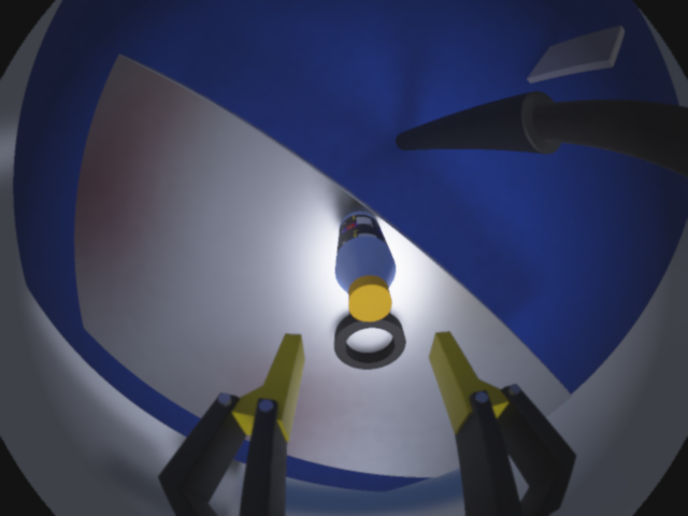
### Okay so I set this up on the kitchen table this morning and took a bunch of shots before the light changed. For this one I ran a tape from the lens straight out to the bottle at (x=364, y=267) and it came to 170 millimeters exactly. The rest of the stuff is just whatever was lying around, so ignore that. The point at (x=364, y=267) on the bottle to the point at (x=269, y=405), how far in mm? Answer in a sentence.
Going straight from the point at (x=364, y=267) on the bottle to the point at (x=269, y=405) covers 121 millimeters.

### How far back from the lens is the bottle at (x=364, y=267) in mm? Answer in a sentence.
Relative to the camera, the bottle at (x=364, y=267) sits at a depth of 170 millimeters.

